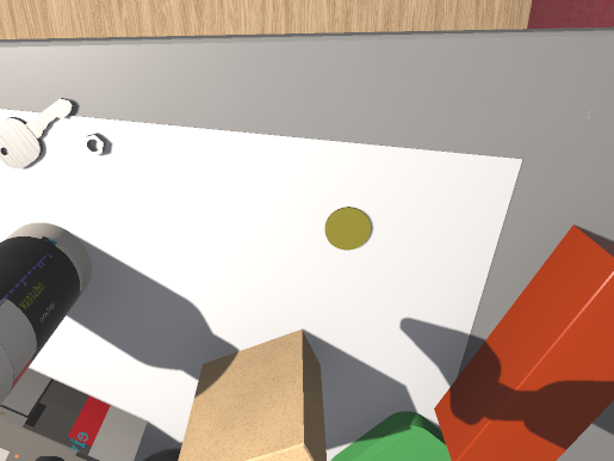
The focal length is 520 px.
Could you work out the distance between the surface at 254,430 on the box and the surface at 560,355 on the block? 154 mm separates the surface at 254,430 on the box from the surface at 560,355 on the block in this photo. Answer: 154 mm
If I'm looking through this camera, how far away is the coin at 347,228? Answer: Around 279 mm
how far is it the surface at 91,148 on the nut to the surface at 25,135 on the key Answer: Around 33 mm
